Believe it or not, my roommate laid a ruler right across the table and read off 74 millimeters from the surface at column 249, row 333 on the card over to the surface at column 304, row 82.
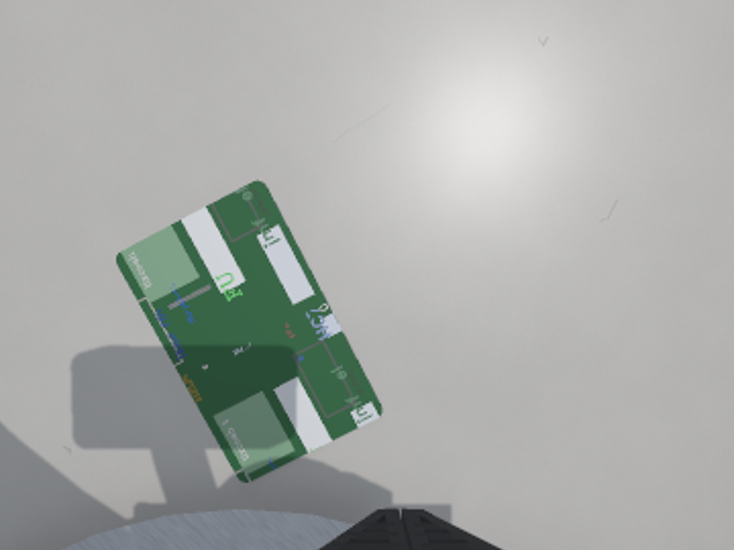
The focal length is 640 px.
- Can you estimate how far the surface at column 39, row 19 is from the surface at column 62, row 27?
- 6 millimeters.
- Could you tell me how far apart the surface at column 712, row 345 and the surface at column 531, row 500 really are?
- 72 millimeters.
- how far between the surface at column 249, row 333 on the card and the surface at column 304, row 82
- 74 millimeters.
